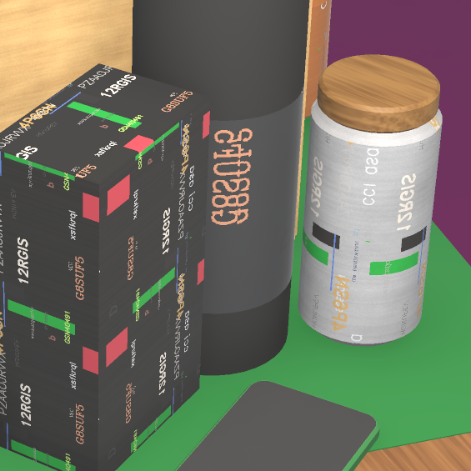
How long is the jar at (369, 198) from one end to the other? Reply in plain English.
157 millimetres or so.
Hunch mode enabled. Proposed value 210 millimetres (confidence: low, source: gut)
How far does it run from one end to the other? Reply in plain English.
About 157 millimetres, I think.
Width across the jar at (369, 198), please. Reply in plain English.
67 millimetres or so.
